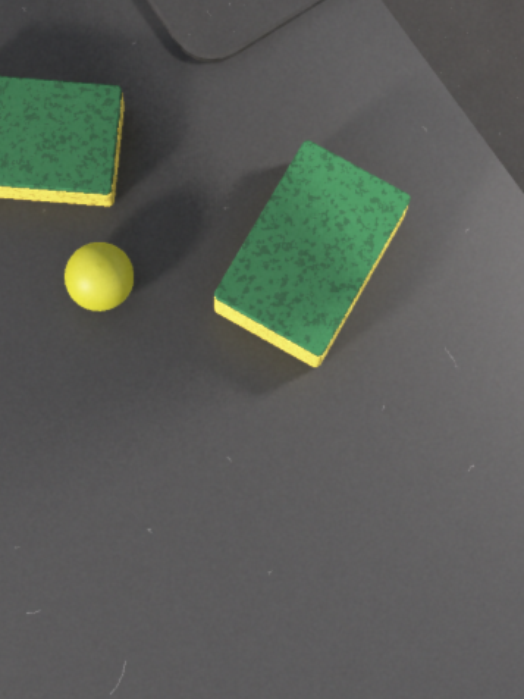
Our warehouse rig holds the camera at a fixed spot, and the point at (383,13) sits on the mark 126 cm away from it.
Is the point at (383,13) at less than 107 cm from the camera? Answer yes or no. No
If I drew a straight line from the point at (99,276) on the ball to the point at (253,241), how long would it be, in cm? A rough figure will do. 11 cm
